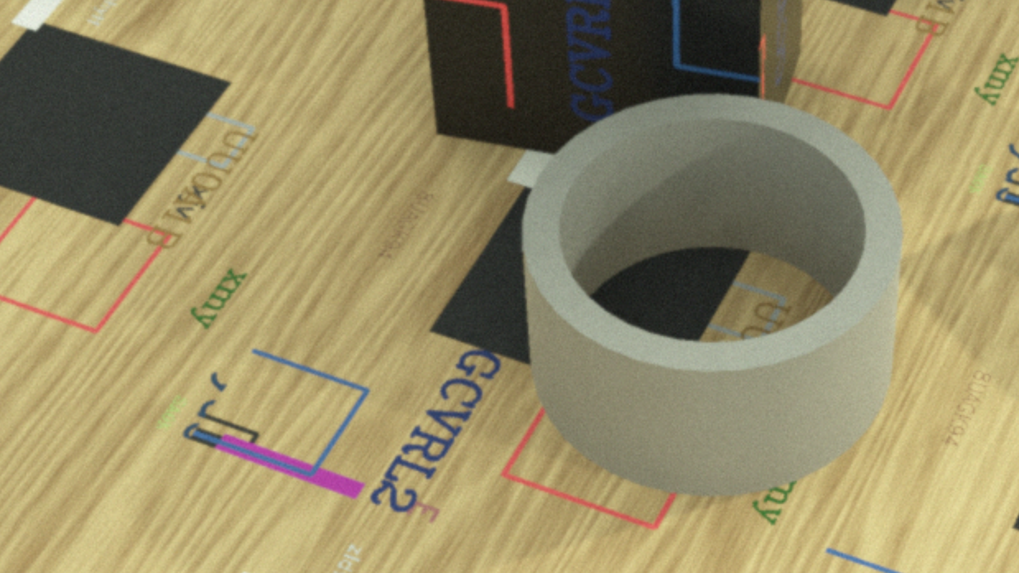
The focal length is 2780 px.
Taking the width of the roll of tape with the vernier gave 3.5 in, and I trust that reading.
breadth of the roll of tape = 3.5 in.
